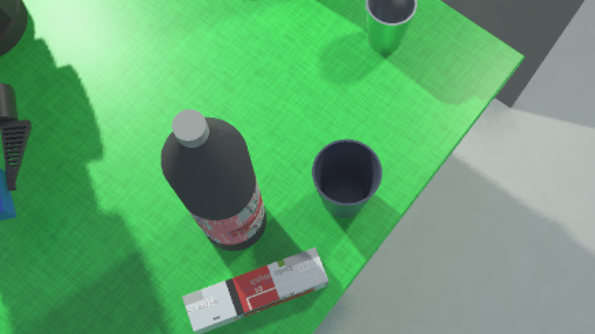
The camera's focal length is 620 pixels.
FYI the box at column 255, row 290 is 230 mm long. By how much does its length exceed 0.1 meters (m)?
0.13 meters
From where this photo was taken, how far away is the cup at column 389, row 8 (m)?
1.148 meters
